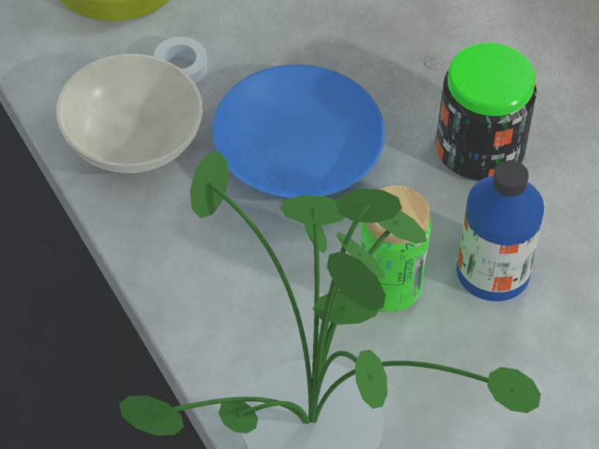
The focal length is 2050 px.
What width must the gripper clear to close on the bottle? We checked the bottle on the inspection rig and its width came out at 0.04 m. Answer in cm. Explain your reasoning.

Physical size ≈ 4.0 cm, as given
So the width is 4.0 cm.
